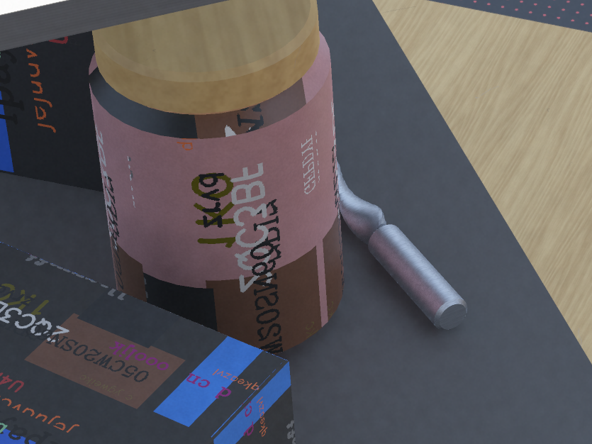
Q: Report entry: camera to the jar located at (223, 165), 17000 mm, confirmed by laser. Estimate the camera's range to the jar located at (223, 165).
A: I think there's been a mix-up: it looks like 751 mm, not 17000 mm.
